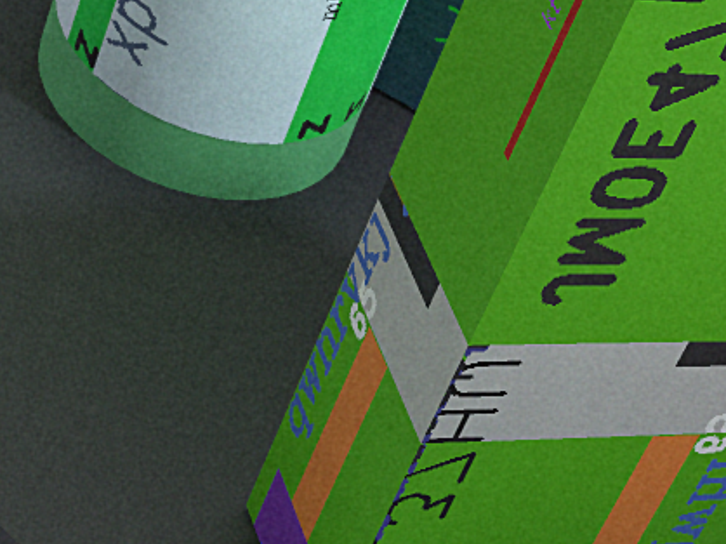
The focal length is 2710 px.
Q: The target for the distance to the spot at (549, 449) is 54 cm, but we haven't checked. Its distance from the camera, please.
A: 42.1 cm.
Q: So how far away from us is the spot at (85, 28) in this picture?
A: 51.6 cm.
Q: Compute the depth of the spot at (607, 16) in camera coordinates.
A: 36 cm.
